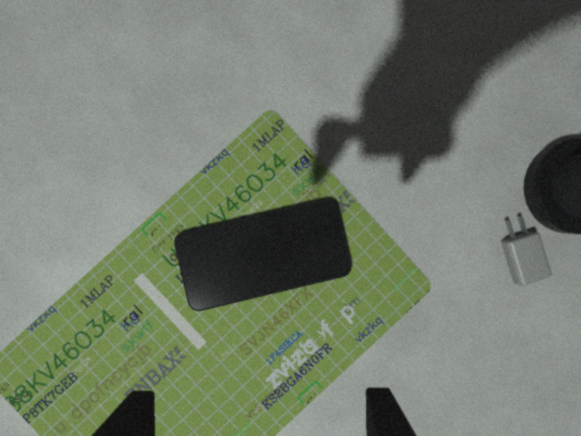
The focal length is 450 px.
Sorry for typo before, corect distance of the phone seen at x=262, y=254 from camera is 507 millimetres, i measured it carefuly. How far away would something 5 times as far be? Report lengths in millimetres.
2535
